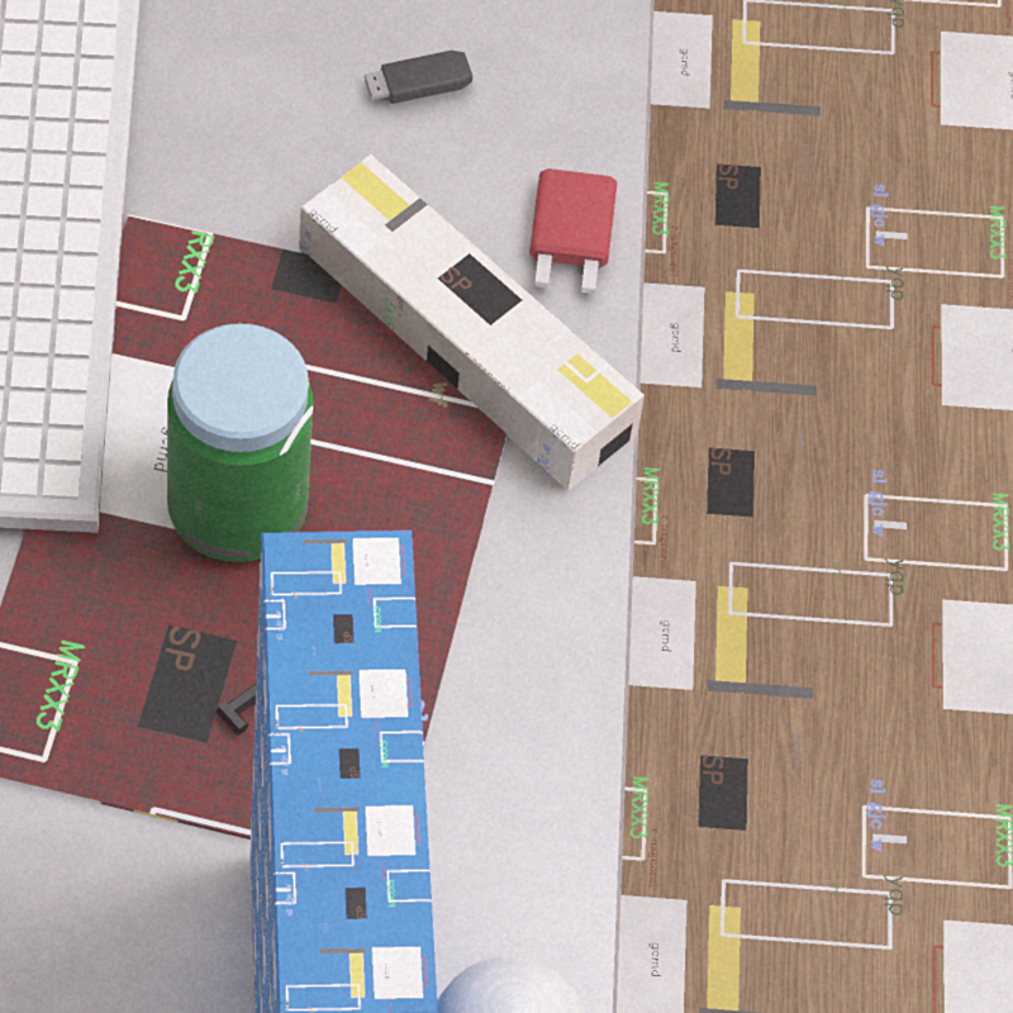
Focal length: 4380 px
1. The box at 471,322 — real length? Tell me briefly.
Approximately 0.19 m.
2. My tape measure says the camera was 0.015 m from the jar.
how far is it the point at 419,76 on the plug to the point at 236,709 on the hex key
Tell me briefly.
approx 0.36 m
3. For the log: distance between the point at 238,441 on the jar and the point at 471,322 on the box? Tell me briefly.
Around 0.17 m.
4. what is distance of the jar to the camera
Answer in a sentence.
It looks closer to 1.89 m, so I'd double-check that 0.015 m.
